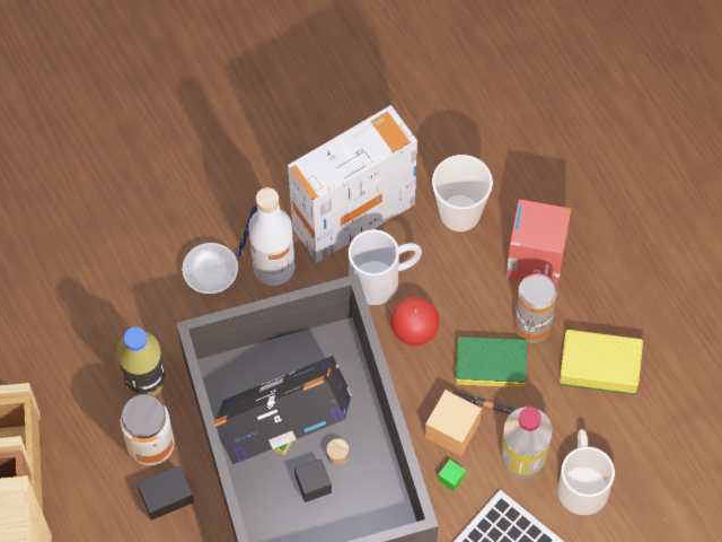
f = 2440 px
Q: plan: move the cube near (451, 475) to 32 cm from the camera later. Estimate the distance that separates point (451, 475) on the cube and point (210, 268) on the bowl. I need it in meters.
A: 0.47 meters
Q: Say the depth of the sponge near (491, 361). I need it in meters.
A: 3.43 meters
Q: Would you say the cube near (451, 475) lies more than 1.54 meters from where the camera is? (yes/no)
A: yes
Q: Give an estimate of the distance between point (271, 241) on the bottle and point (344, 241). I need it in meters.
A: 0.17 meters
